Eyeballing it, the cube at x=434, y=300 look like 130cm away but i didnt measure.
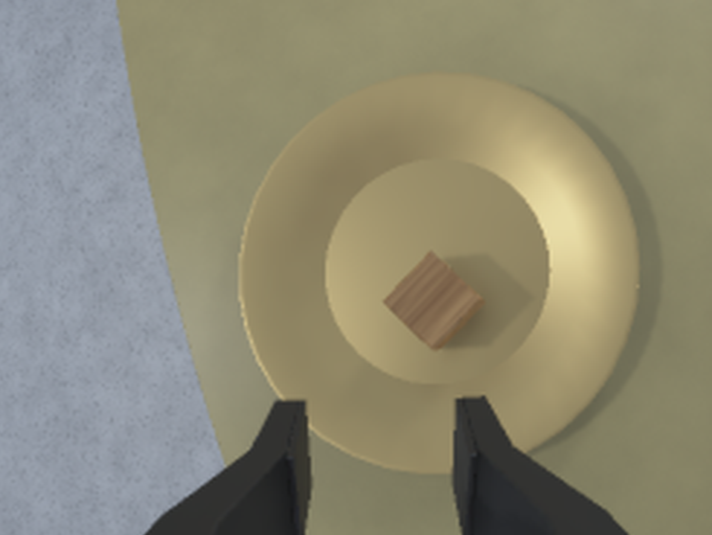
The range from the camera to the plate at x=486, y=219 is 38.2cm.
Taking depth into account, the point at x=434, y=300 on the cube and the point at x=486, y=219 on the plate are 7cm apart.
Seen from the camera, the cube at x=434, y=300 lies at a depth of 34.6cm.
